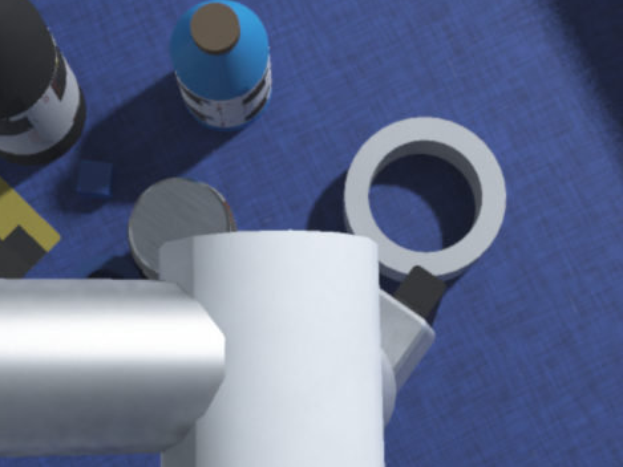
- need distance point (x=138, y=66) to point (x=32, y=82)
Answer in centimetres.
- 20 cm
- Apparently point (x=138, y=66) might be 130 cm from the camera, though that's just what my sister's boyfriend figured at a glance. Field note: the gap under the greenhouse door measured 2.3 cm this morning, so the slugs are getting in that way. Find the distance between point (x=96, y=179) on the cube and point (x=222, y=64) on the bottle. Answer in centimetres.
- 15.6 cm
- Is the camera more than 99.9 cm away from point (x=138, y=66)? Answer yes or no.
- yes
